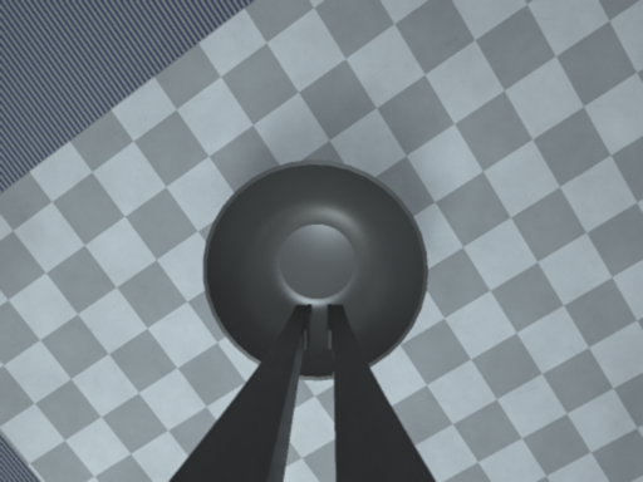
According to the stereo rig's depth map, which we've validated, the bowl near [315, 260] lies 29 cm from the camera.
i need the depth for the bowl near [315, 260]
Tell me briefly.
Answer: The depth is 29 cm.
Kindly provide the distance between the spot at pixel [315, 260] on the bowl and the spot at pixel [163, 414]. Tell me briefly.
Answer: It comes to 20.5 cm.
